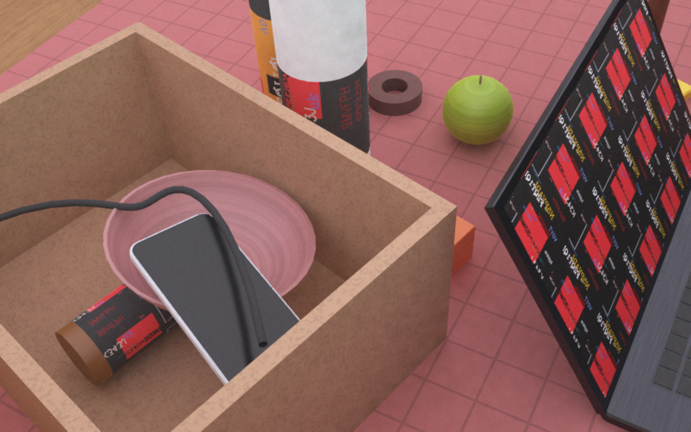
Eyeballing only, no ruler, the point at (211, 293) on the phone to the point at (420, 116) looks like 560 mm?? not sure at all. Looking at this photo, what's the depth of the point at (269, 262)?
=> 697 mm
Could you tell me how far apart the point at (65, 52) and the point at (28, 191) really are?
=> 359 mm
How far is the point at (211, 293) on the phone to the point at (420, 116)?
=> 415 mm
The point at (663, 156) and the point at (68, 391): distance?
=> 596 mm
